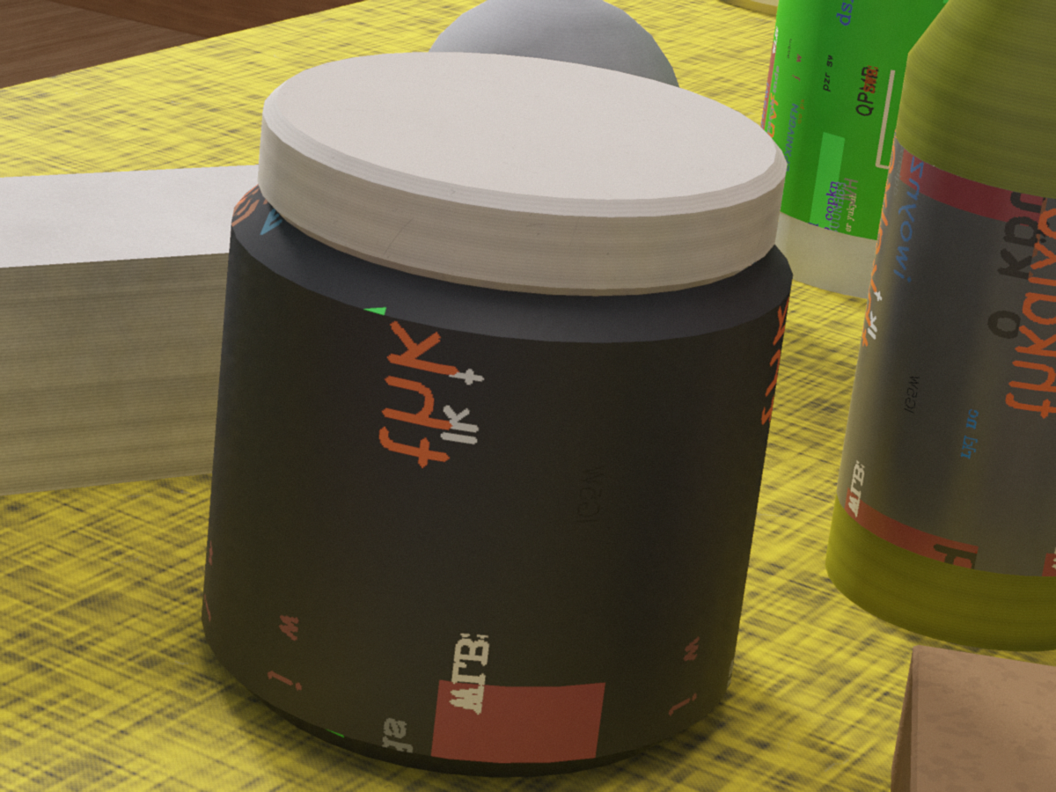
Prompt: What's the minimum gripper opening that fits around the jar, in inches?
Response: 3.4 in

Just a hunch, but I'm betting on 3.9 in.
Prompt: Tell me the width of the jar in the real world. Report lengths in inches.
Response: 3.4 in

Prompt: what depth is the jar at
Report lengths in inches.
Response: 16 in

